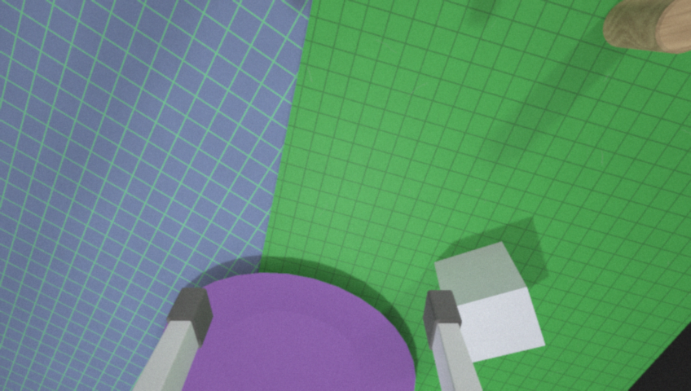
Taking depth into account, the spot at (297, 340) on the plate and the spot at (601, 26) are 14.5 inches apart.
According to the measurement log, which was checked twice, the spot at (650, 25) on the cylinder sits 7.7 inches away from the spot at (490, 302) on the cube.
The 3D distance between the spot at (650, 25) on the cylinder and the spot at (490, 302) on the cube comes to 7.7 inches.
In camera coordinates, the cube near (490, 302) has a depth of 10.8 inches.
